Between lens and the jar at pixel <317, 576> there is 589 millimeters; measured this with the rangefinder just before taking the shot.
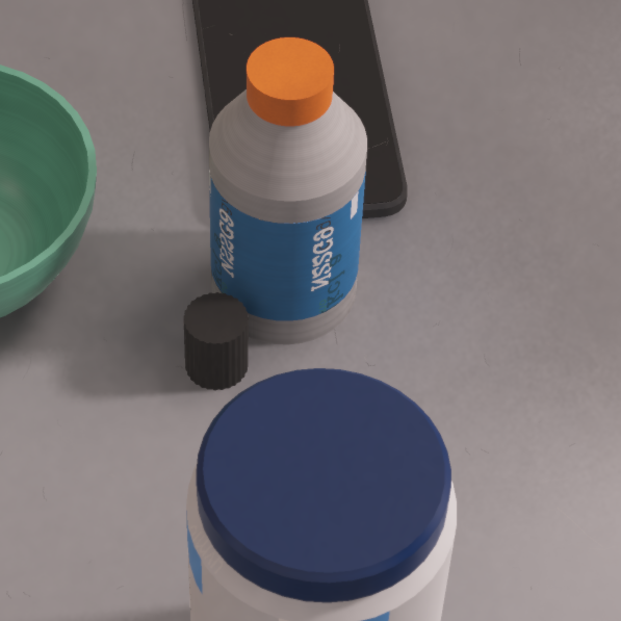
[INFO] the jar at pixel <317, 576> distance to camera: 589 millimeters
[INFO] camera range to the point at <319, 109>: 745 millimeters
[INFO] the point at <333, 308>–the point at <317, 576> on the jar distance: 247 millimeters
